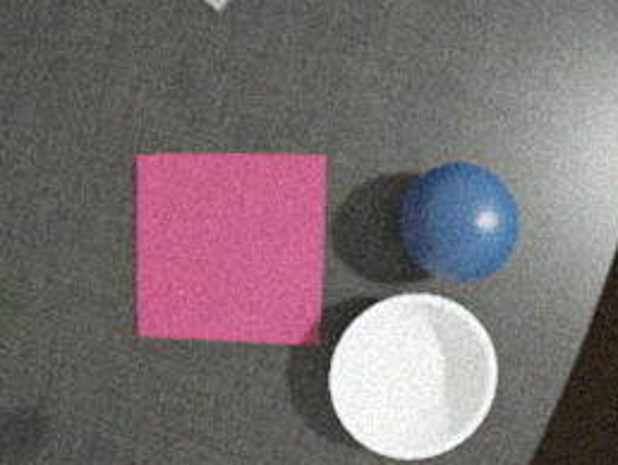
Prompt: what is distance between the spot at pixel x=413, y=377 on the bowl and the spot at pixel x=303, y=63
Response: 0.175 metres

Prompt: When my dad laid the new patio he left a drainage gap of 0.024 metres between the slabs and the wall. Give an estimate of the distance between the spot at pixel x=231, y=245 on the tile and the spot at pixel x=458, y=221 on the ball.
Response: 0.118 metres

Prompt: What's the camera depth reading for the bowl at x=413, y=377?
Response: 0.299 metres

